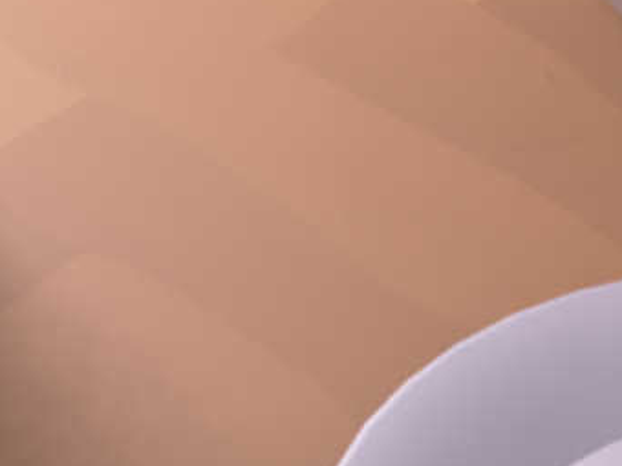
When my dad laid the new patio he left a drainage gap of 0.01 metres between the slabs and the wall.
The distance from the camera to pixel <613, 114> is 1.45 metres.
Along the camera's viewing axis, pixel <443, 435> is 1.32 metres out.
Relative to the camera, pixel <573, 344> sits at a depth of 1.34 metres.
